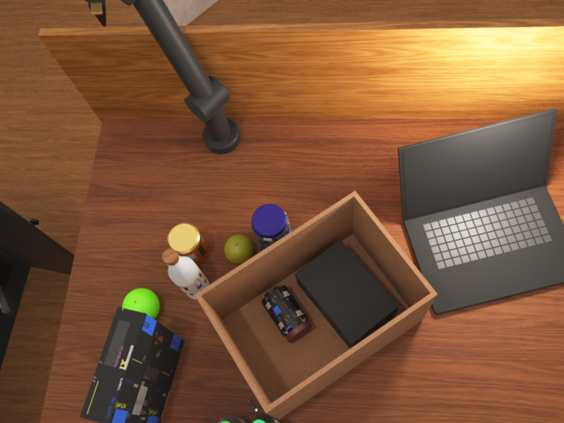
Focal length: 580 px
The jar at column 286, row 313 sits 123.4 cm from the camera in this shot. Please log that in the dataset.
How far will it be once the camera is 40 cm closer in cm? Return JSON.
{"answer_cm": 83.4}
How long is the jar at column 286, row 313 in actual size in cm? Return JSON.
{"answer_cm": 11.9}
